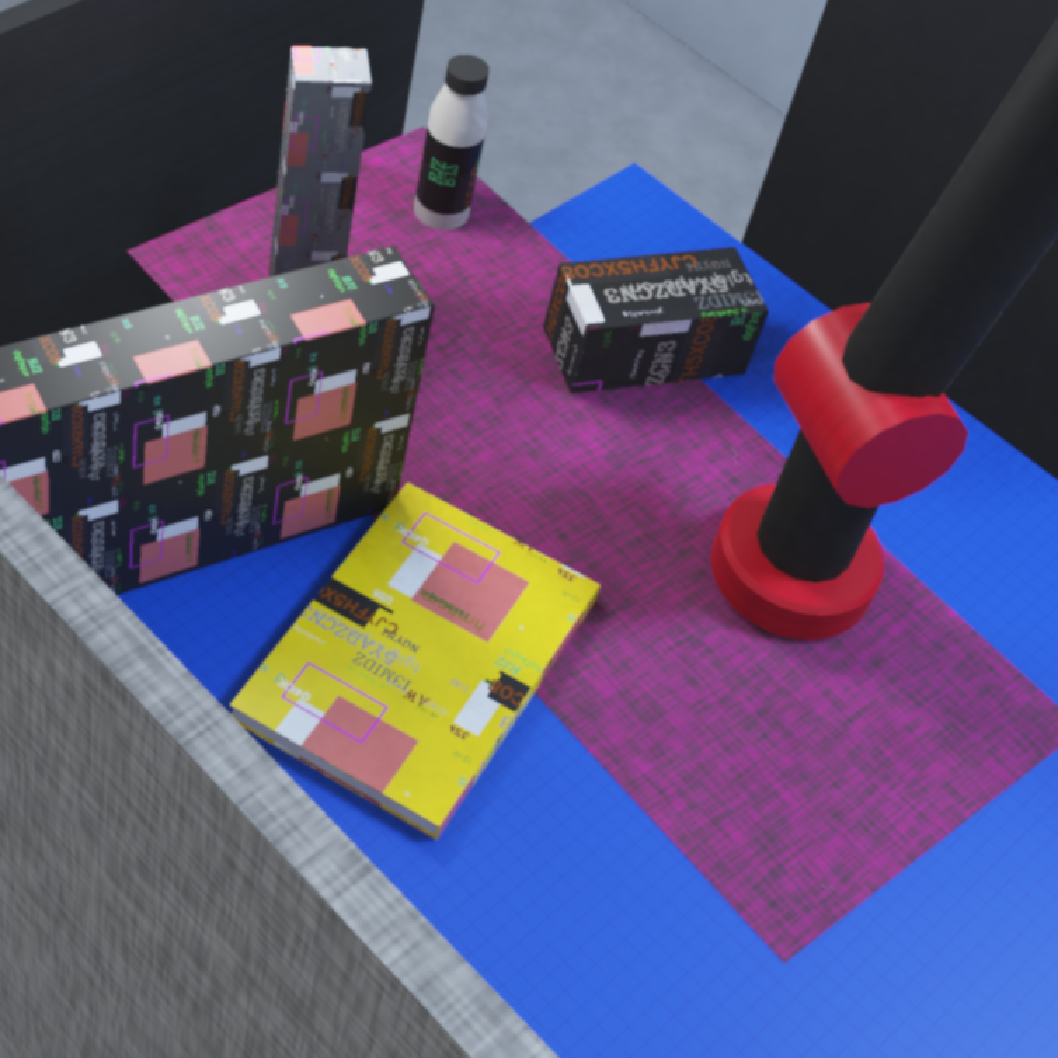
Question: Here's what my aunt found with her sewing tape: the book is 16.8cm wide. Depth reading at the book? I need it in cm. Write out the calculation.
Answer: Actual size: about 16.8 cm, as given
Opposite edges: (322, 590), (516, 719)
Apparent size = sqrt((516 - 322)^2 + (719 - 590)^2) = 233 px
Focal length: about 1910 px
Depth = focal length * actual size / apparent size = 1910 * 16.8 / 233 = 137.7 cm
